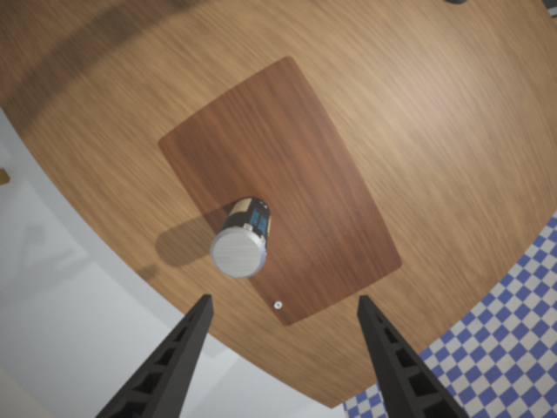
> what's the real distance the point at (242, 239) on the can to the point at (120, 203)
25.1cm
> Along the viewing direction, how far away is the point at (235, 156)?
36cm
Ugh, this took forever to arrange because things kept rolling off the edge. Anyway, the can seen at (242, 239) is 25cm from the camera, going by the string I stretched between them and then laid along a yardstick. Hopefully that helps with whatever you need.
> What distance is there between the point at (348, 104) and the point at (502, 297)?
53.1cm
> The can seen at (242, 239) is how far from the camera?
25cm
